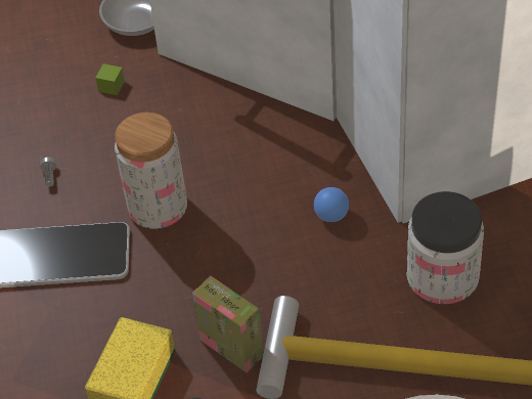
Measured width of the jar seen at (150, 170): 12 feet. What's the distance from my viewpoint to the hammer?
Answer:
4.6 feet.
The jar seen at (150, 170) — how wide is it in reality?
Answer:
It looks closer to 0.2 feet, so I'd double-check that 12 feet.
